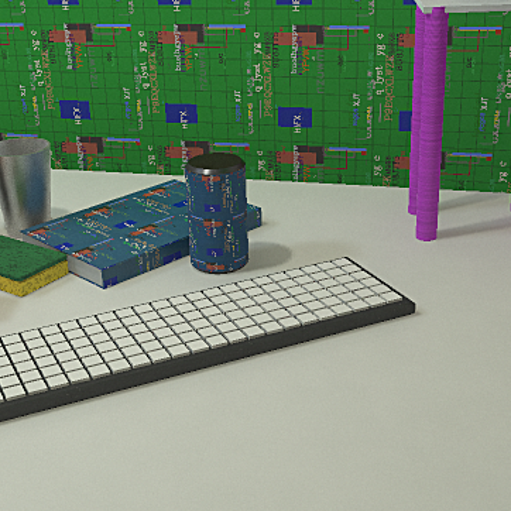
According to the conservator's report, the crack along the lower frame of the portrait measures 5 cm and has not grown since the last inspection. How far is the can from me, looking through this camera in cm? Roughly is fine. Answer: 103
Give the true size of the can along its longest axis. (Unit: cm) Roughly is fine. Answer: 13
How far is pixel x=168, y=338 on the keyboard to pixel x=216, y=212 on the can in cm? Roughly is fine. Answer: 19
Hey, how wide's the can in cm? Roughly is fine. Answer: 6
